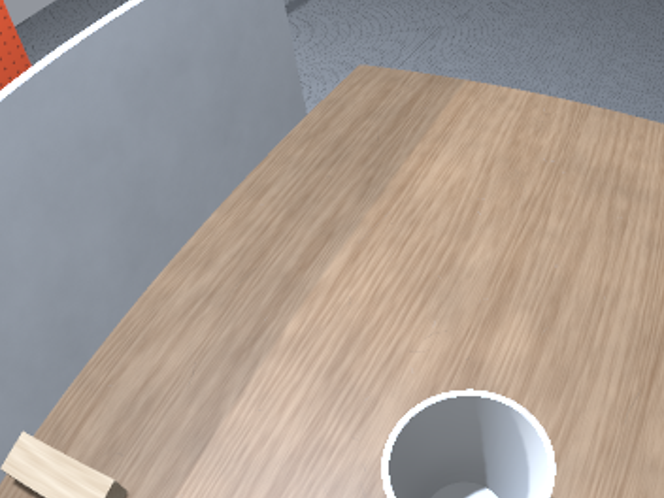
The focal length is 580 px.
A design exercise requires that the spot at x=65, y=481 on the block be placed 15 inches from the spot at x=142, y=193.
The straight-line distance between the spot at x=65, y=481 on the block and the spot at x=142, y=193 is 11.9 inches.
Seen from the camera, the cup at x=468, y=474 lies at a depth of 11.1 inches.
